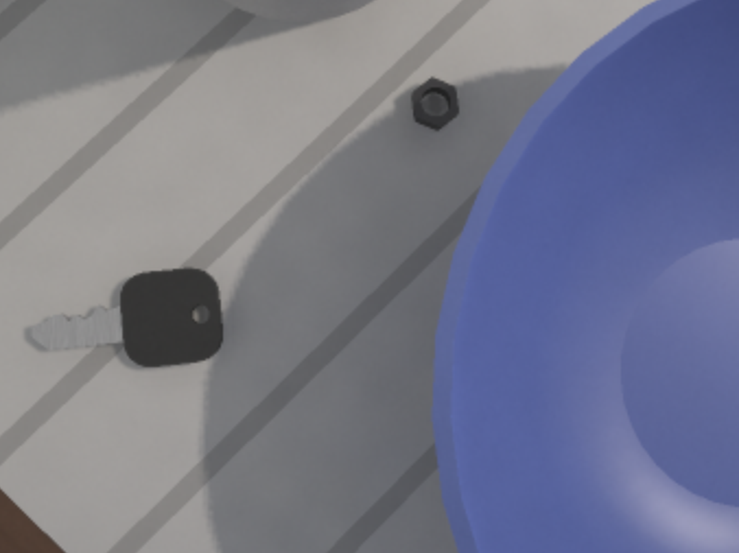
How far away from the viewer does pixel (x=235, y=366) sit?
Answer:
19.2 cm
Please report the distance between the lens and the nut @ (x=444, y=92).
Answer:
19.1 cm
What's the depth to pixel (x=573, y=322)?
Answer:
18.7 cm
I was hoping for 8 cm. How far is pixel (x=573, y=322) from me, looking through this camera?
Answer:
18.7 cm
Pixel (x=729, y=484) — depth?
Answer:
18.8 cm
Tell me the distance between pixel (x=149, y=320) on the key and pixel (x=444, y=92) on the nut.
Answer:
8 cm
